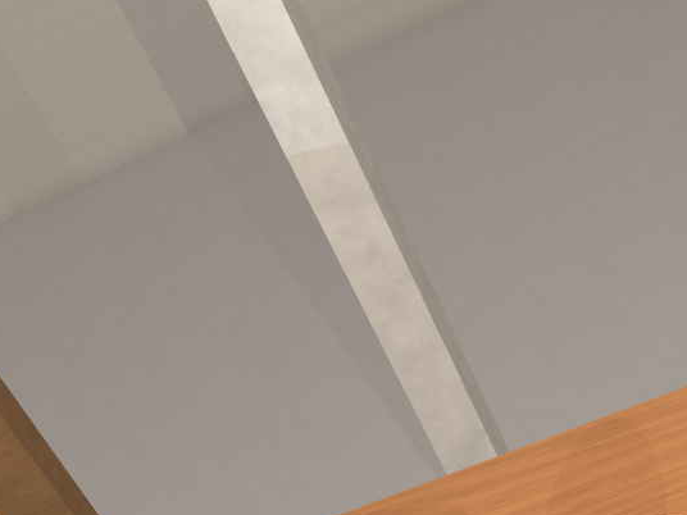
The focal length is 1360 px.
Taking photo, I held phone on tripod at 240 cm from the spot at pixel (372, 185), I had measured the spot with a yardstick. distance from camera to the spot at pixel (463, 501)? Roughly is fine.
109 cm
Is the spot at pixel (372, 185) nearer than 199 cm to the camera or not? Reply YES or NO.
NO
